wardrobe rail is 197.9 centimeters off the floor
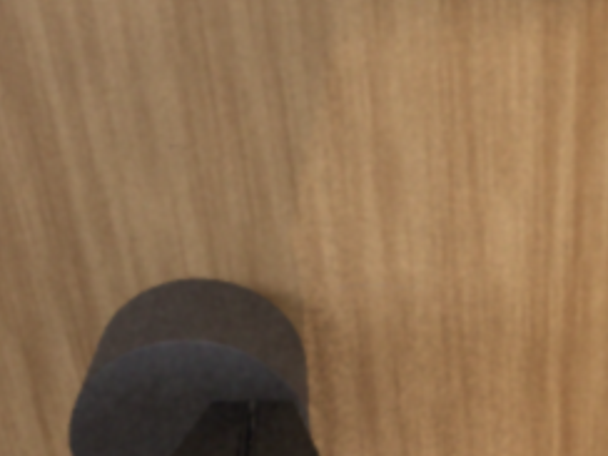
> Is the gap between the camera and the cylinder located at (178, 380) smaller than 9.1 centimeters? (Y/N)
N.
